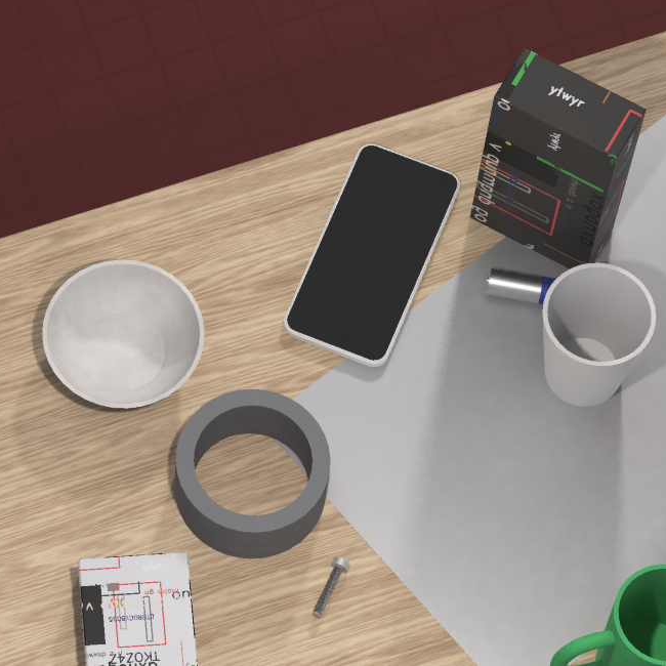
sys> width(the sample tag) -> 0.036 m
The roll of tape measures 0.1 m across.
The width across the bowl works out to 0.11 m.
